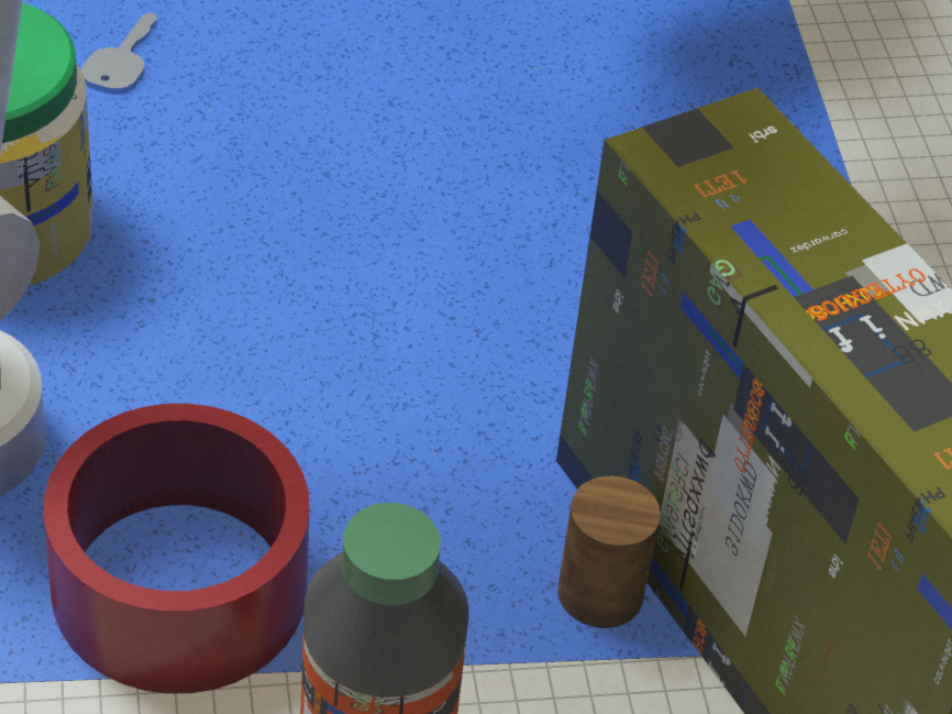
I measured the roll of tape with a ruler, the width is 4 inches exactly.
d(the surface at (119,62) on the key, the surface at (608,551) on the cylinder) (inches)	16
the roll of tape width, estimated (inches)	4
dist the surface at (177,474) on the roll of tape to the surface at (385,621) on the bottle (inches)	7
